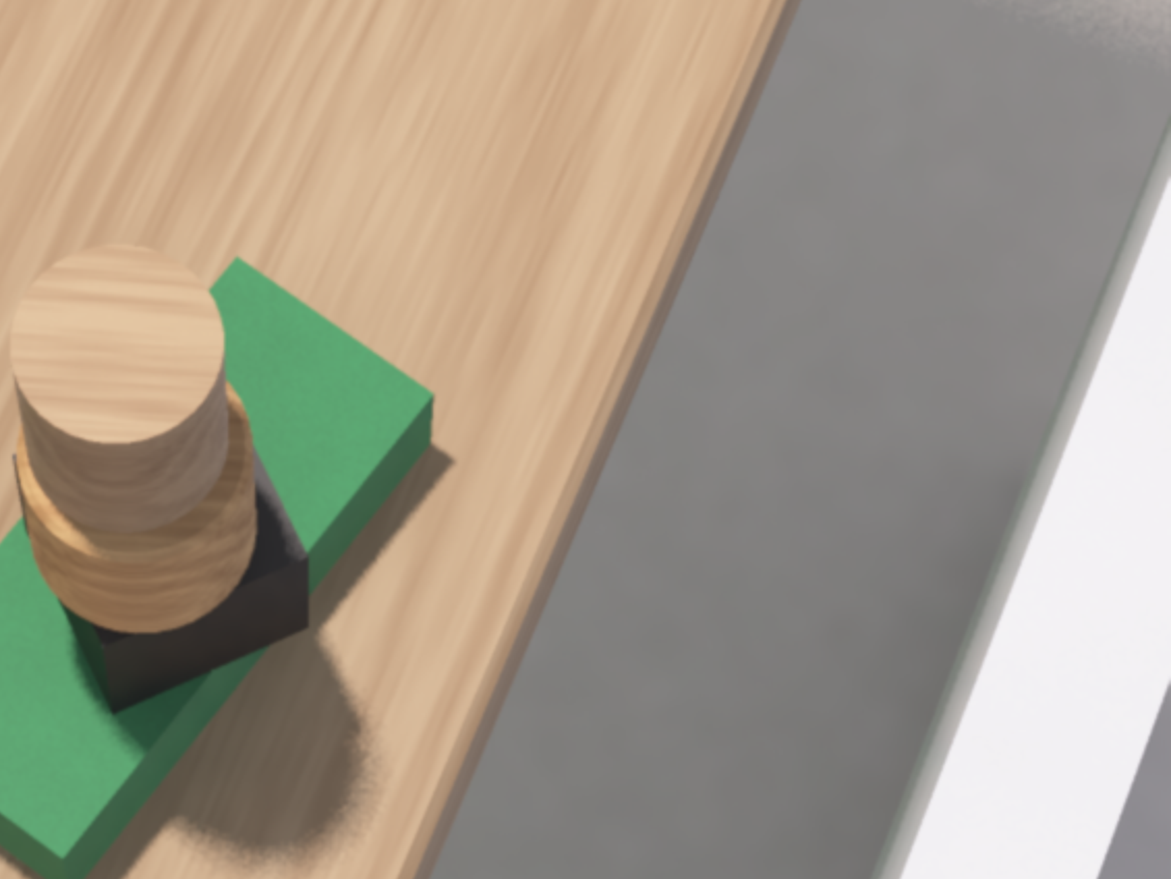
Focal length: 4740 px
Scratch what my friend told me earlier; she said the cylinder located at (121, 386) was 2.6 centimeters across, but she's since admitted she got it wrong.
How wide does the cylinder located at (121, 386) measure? 2.5 centimeters
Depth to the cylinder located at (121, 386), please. 58.2 centimeters
